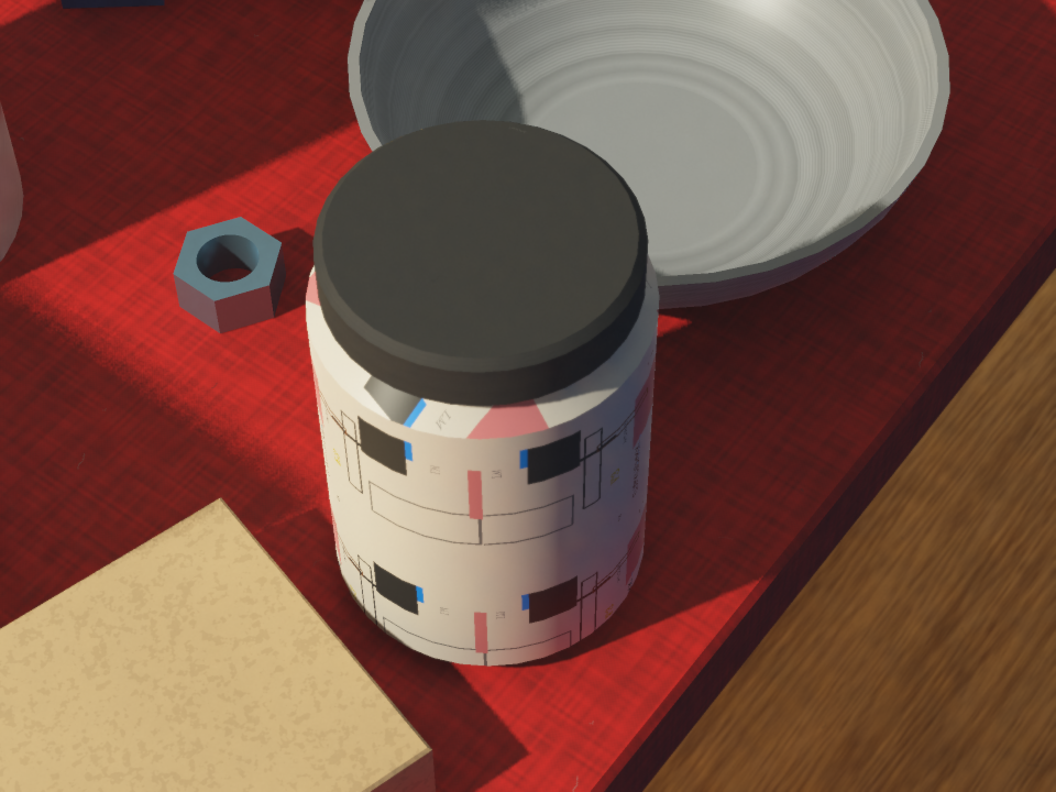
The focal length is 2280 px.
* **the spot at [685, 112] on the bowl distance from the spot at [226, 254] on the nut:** 13.6 cm.
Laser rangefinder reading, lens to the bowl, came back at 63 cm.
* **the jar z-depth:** 44.3 cm.
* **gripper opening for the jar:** 7 cm.
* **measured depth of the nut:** 59.7 cm.
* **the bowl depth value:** 63 cm.
